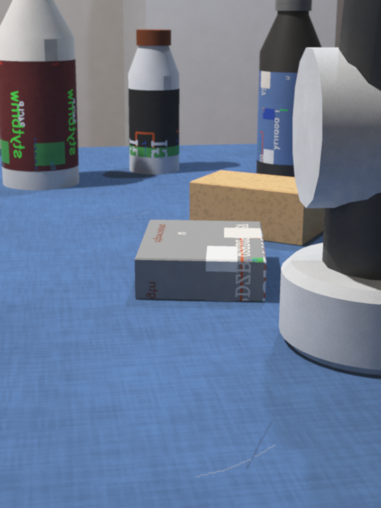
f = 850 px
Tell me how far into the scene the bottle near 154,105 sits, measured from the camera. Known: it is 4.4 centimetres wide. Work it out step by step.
True size ≈ 4.4 cm, as given
Endpoints: (128, 101), (179, 101)
Size in pixels = 179 - 128 = 51 px
Distance from the camera = focal length · true size / size in pixels = 850 · 4.4 / 51 = 73.3 cm
